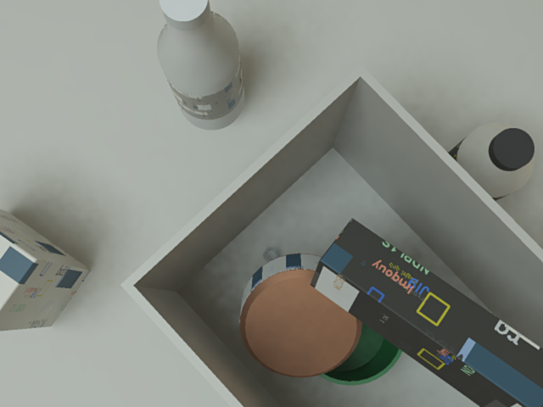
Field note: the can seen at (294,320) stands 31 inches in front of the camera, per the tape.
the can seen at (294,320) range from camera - 31 inches
